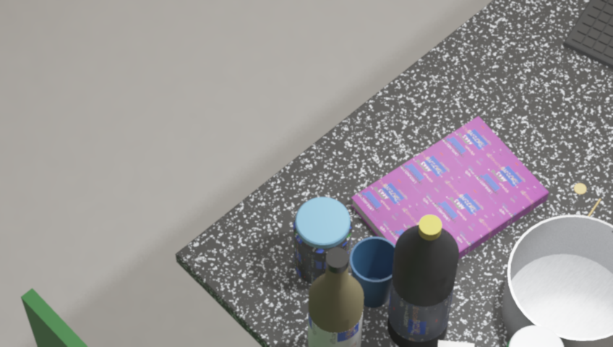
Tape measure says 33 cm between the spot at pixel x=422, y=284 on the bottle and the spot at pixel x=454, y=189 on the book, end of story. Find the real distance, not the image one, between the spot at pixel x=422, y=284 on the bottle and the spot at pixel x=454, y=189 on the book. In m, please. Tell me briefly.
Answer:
I get 0.33 m.
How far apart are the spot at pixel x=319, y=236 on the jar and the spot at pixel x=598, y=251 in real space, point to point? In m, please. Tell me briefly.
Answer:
0.42 m
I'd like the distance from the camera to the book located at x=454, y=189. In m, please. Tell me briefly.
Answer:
2.53 m from the camera.
